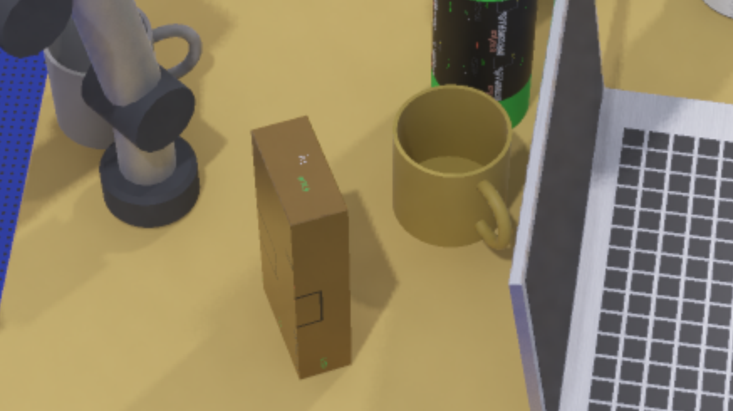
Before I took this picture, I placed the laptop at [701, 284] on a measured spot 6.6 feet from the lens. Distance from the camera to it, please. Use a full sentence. The camera is separated from the laptop at [701, 284] by 6.6 feet.
